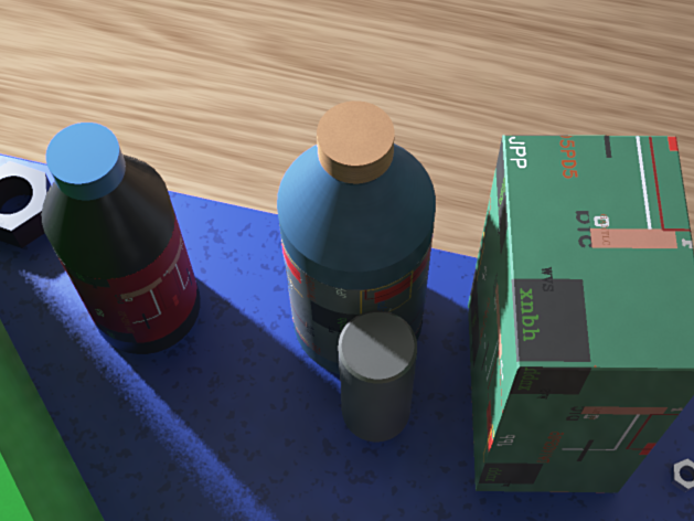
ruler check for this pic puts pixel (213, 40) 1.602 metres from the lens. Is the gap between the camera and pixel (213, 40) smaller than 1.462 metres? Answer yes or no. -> No
